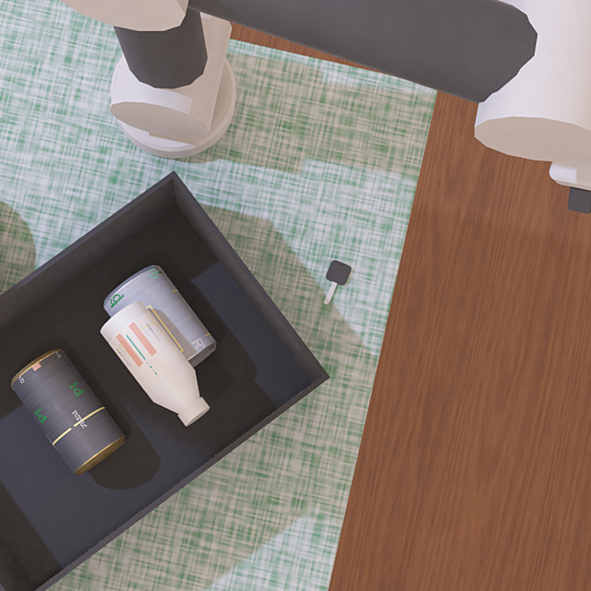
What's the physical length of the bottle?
13.1 cm

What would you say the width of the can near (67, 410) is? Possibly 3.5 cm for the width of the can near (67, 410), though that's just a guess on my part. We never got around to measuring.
6.4 cm

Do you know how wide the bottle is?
5.1 cm

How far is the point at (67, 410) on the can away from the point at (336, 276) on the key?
32.9 cm

